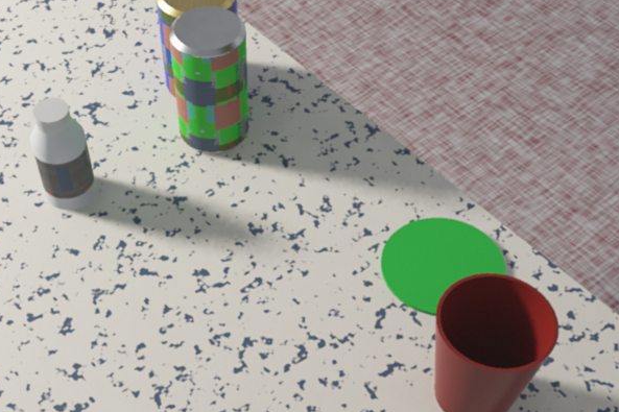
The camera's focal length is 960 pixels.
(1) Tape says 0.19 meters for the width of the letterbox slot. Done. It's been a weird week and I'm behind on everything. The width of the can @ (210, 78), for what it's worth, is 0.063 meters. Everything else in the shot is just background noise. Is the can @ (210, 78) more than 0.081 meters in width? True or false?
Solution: False.
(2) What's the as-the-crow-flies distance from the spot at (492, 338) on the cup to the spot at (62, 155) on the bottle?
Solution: I get 0.382 meters.
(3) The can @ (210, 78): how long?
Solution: 0.131 meters end to end.
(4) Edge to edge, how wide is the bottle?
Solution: 0.044 meters wide.
